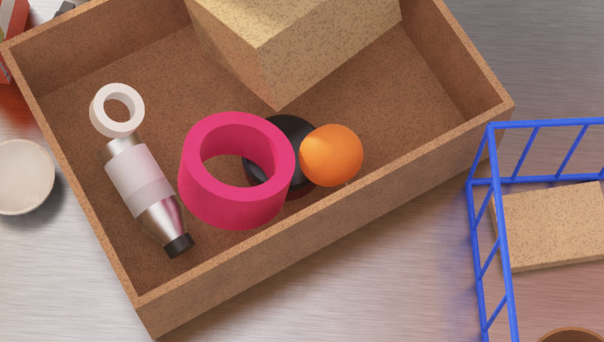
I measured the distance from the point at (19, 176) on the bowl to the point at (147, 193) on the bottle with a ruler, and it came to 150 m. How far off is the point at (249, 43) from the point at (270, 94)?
About 64 millimetres.
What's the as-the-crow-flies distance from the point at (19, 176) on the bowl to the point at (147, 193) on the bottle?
That 150 m doesn't fit this picture. I'd estimate 154 millimetres.
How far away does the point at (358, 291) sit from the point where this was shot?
About 1087 millimetres.
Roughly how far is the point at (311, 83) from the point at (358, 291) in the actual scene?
About 211 millimetres.
